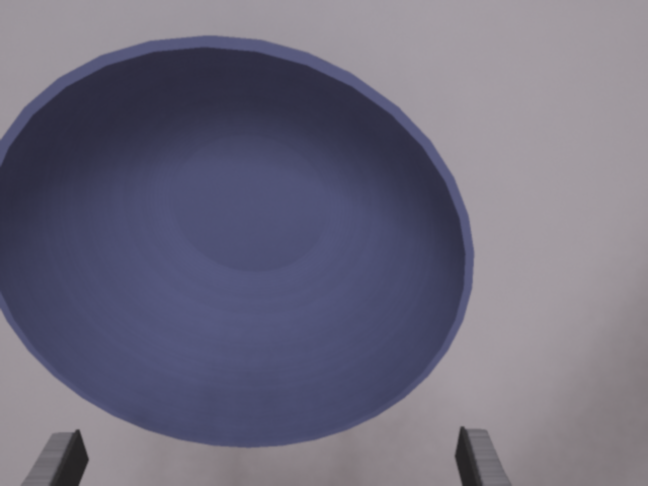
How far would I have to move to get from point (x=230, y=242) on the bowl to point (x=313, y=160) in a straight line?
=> 5.7 cm.
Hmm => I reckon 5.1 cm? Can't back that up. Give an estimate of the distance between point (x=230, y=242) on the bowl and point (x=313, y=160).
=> 5.7 cm.
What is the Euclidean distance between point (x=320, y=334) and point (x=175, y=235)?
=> 8.2 cm.
